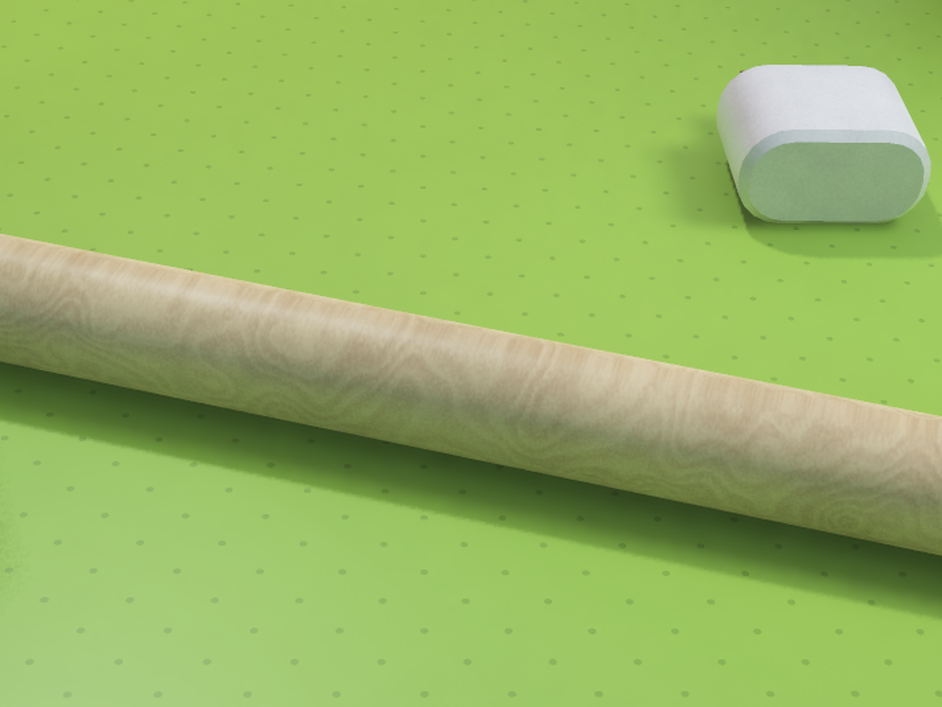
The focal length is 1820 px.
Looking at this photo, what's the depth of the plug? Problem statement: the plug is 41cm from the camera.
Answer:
41cm
